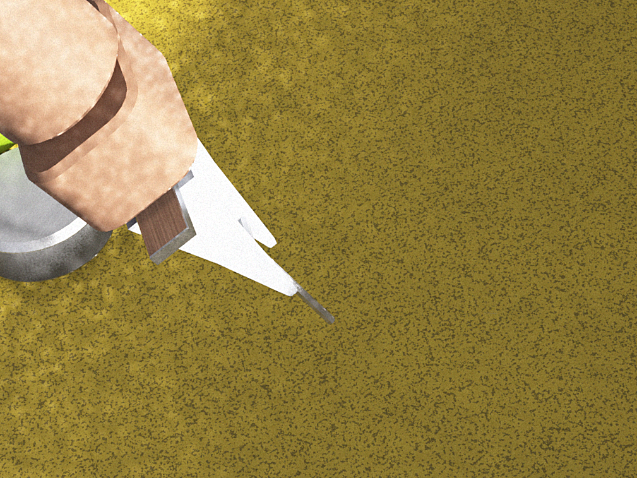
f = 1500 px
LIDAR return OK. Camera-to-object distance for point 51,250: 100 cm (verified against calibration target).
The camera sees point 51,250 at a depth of 100 cm.
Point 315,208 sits 104 cm from the camera.
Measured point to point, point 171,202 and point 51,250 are 33 cm apart.
